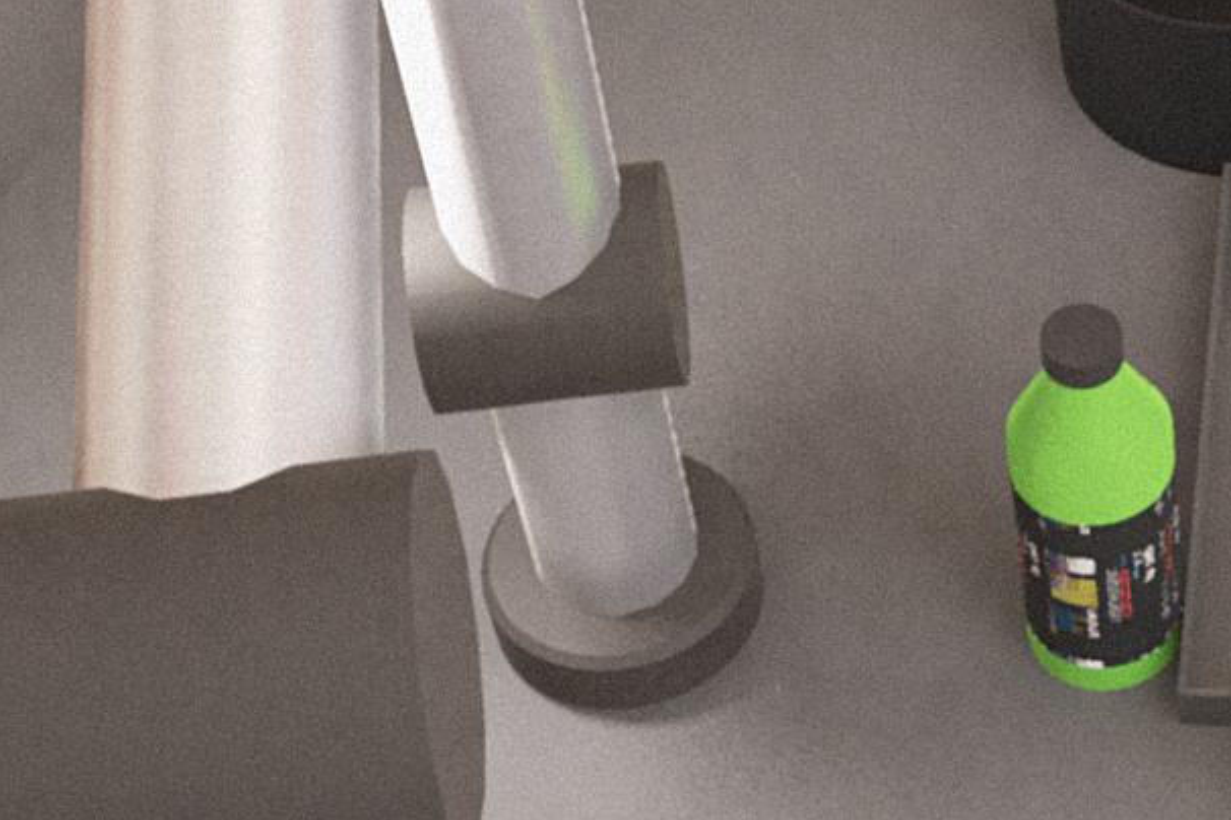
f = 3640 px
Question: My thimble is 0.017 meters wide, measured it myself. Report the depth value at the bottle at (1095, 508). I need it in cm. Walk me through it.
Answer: Physical span: about 6.0 cm
Edges: (1013, 503), (1175, 490)
Span in pixels = sqrt((1175 - 1013)^2 + (503 - 490)^2) = 163 px
Depth = focal length * physical span / span in pixels = 3640 * 6.0 / 163 = 134.0 cm
